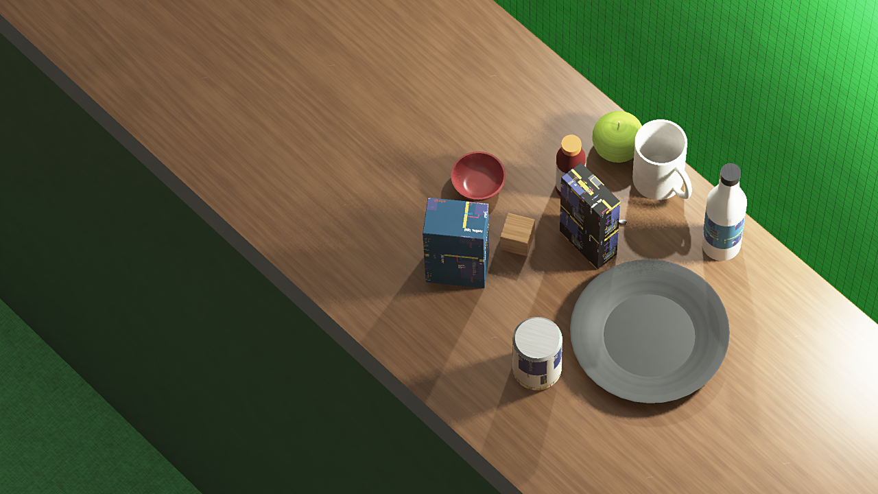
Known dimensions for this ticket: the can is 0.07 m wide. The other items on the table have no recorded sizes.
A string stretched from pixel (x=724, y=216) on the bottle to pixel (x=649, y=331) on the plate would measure 0.21 m.
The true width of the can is 0.07 m.
